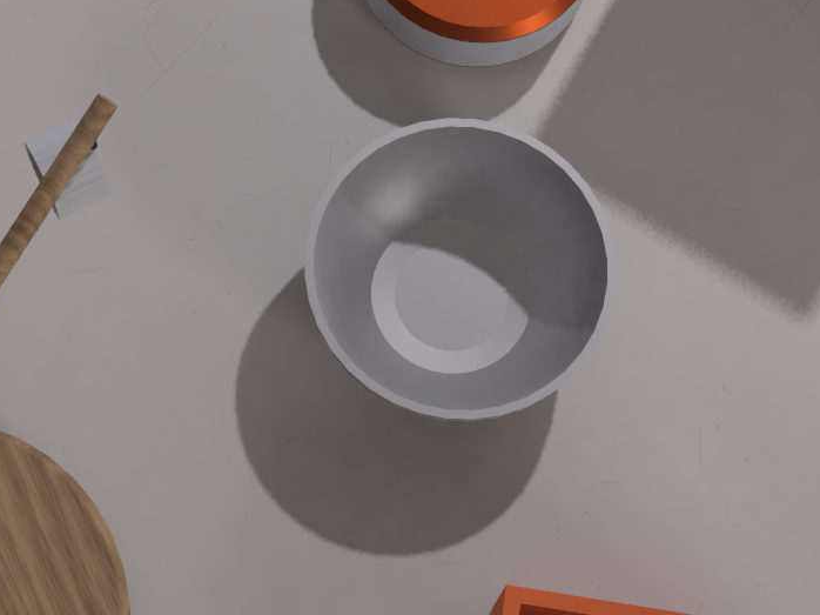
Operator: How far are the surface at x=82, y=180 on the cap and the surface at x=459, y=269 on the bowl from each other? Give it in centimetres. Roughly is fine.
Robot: 28 centimetres
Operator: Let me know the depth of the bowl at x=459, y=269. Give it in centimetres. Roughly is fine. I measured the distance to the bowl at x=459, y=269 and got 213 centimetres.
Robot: 213 centimetres
